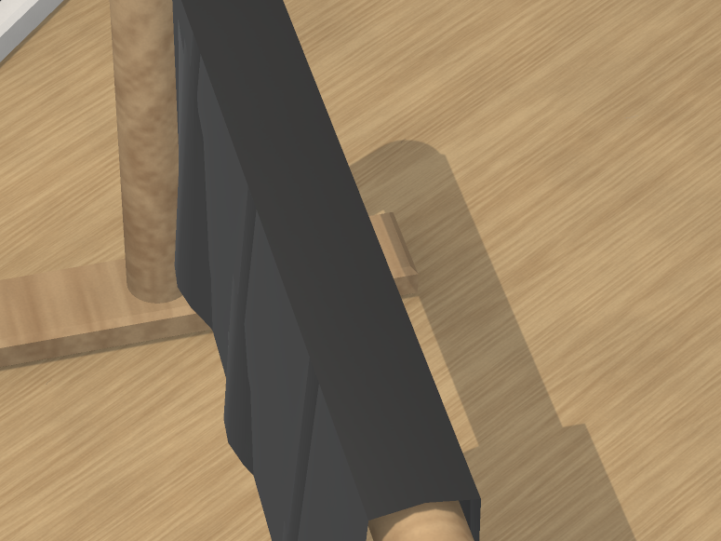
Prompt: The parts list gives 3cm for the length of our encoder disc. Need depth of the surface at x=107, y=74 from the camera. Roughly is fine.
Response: Depth: 110cm.

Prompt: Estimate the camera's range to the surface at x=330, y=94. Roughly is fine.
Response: Close to 110cm.

